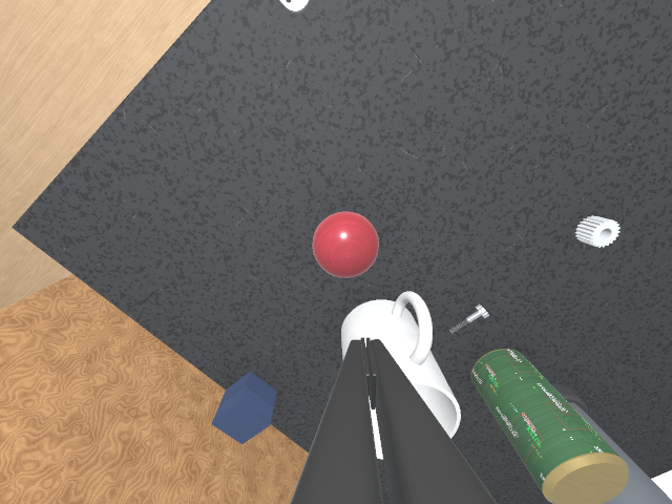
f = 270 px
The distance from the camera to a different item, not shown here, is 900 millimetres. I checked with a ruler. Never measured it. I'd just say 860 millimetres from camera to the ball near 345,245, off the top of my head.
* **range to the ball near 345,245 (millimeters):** 202
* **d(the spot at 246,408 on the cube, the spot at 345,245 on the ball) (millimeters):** 206
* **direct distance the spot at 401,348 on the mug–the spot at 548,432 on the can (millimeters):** 144
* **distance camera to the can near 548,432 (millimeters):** 223
